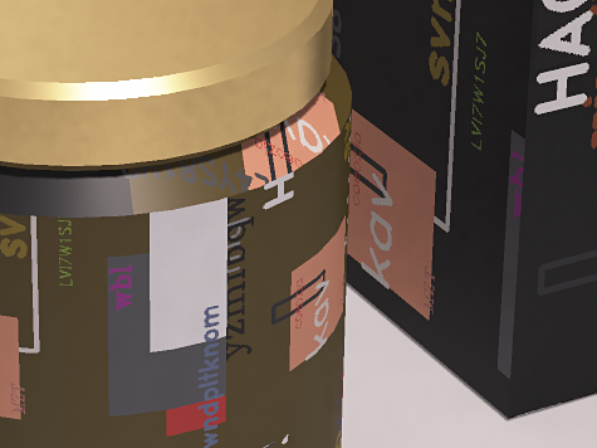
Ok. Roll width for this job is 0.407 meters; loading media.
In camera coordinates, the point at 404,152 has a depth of 0.573 meters.
